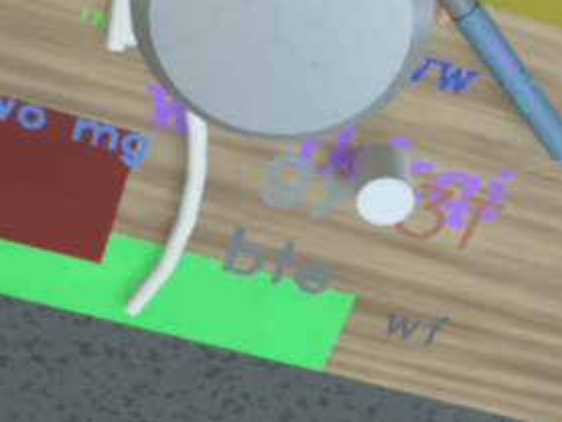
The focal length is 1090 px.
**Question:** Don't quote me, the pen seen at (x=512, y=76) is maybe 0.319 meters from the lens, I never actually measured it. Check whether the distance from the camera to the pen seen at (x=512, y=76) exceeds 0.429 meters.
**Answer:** No.

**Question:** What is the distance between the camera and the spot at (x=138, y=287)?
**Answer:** It's roughly 0.391 meters from the lens.

